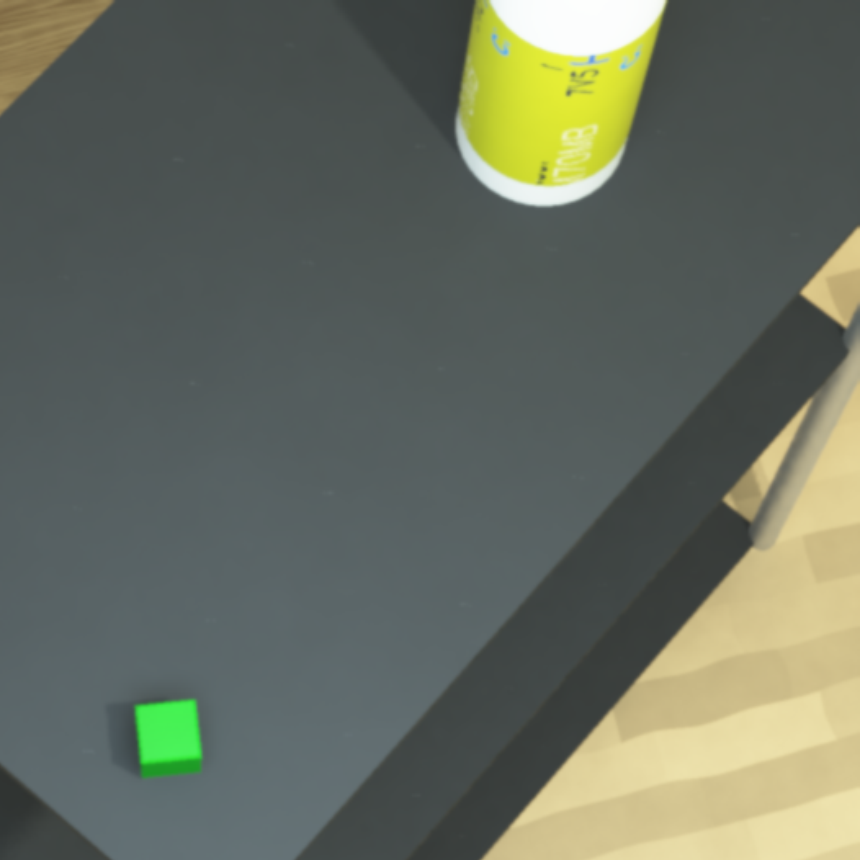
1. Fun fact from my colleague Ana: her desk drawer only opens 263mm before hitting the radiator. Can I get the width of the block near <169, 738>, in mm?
20mm.
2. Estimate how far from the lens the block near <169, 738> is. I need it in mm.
1038mm.
